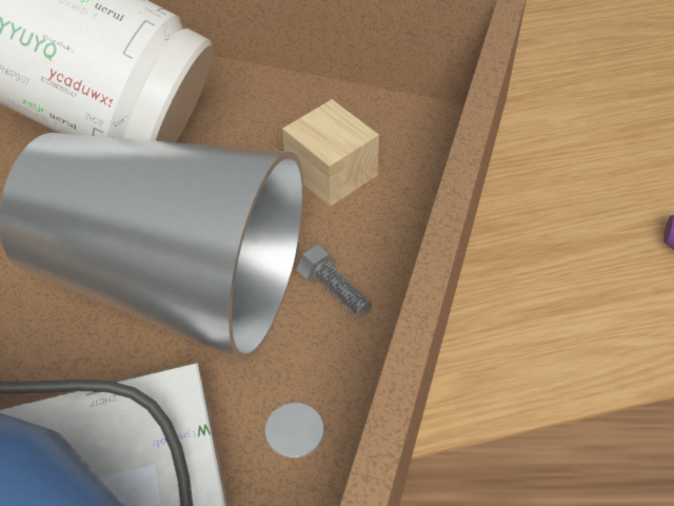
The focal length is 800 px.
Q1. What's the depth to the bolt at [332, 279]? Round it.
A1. 37 cm

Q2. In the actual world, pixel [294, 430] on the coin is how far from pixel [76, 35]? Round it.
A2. 19 cm

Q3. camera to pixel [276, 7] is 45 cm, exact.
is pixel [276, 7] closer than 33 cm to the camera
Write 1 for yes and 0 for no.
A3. 0

